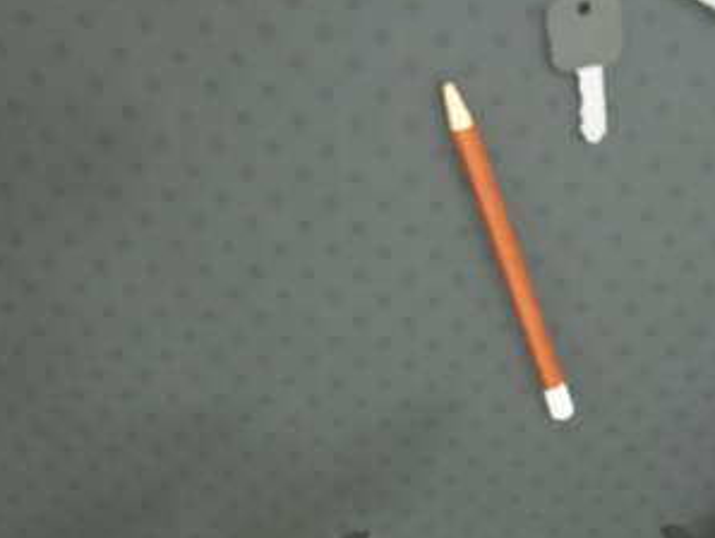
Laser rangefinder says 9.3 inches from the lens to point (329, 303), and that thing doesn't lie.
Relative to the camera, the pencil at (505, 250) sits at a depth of 8.3 inches.
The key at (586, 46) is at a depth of 7.2 inches.
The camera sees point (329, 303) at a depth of 9.3 inches.
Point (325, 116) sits 8.2 inches from the camera.
